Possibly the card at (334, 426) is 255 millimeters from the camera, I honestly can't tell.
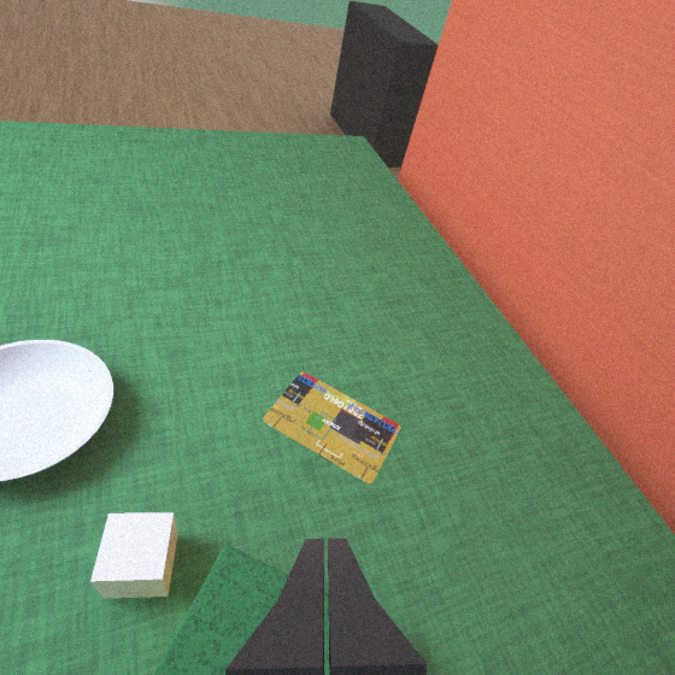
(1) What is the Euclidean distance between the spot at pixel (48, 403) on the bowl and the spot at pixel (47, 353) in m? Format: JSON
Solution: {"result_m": 0.034}
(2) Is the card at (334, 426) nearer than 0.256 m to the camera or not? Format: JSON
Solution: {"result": false}
